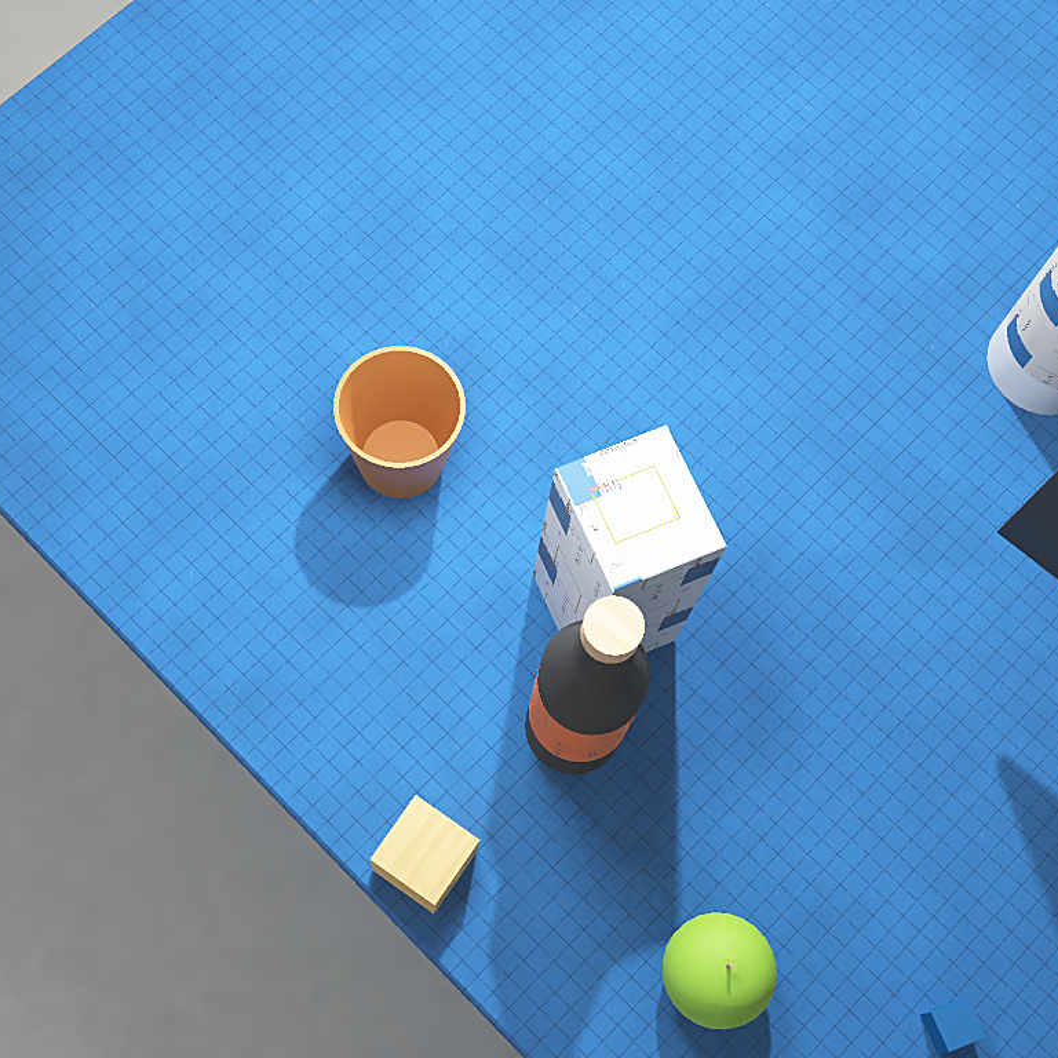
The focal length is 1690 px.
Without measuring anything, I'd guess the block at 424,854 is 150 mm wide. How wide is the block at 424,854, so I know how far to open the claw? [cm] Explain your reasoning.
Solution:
Depth ≈ 97.5 cm
Edge pixels: (391, 830), (458, 877)
Size in pixels = √((458 - 391)² + (877 - 830)²) = 82 px
Physical size = depth · size in pixels / focal length = 97.5 · 82 / 1690 = 4.7 cm
